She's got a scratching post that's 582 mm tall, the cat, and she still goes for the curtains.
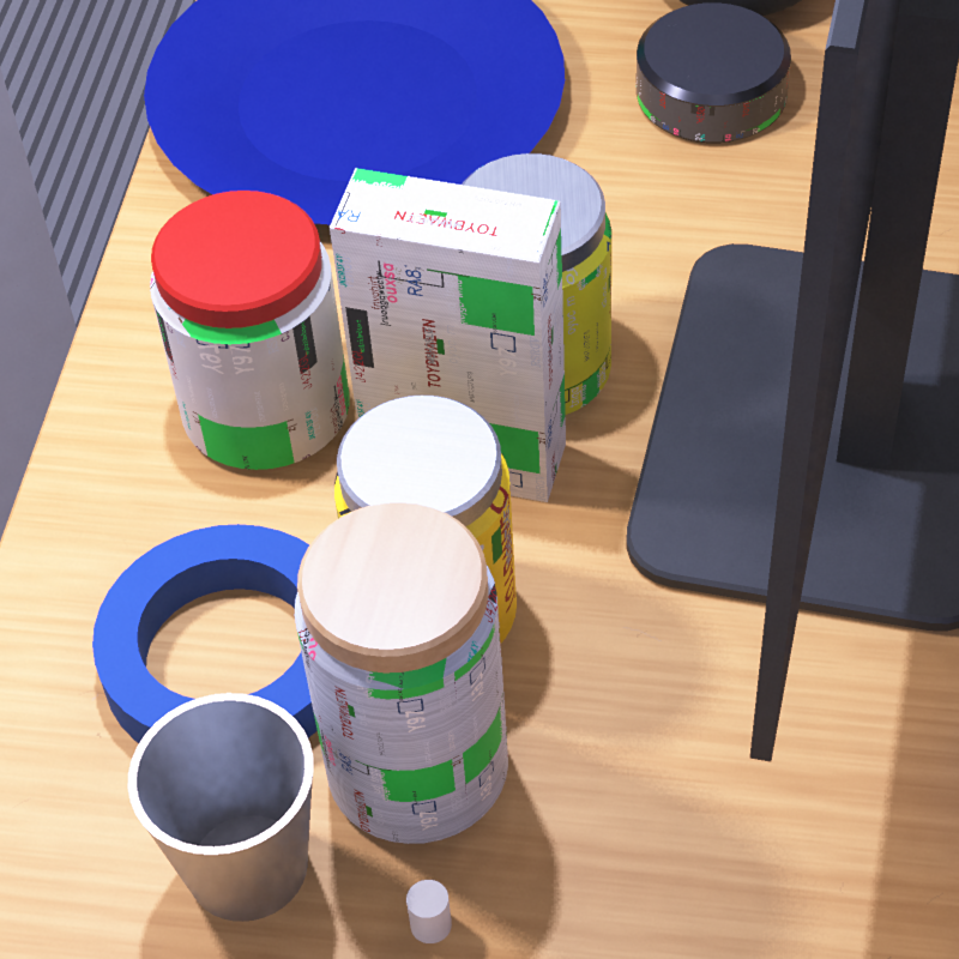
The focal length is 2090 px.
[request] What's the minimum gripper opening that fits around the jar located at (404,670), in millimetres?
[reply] Roughly 76 mm.
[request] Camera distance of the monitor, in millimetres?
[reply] Somewhere near 998 mm.
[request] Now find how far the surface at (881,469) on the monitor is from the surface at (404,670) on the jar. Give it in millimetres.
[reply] I get 310 mm.
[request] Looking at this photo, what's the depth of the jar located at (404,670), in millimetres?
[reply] Around 785 mm.
